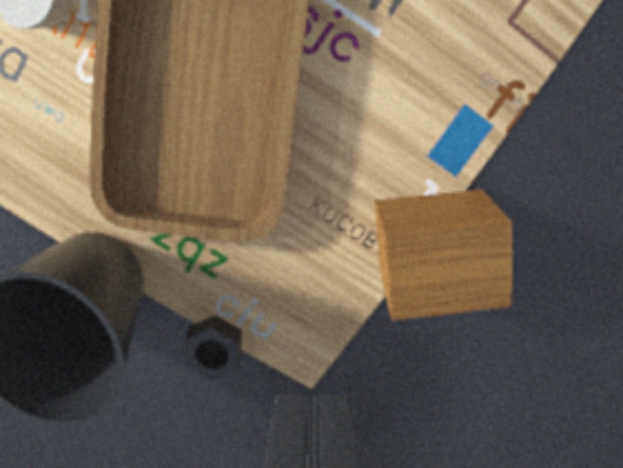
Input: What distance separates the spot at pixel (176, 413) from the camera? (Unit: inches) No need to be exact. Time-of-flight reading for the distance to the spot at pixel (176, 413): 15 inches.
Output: 15 inches
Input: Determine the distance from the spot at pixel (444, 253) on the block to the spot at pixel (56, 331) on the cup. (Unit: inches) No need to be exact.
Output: 9 inches
